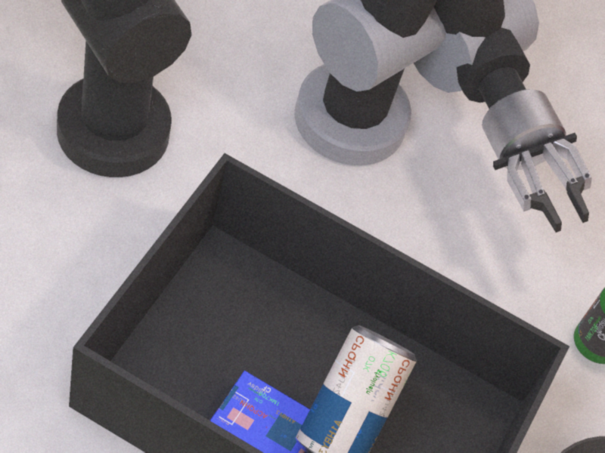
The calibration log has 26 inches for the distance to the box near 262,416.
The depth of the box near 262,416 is 26 inches.
